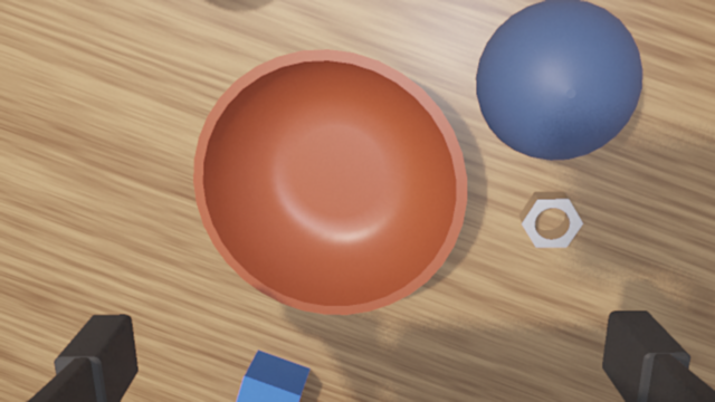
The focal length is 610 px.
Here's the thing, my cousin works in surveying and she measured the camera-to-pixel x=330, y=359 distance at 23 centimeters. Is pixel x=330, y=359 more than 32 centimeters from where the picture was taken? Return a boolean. false
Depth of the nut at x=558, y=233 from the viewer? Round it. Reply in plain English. Relative to the camera, the nut at x=558, y=233 sits at a depth of 20 centimeters.
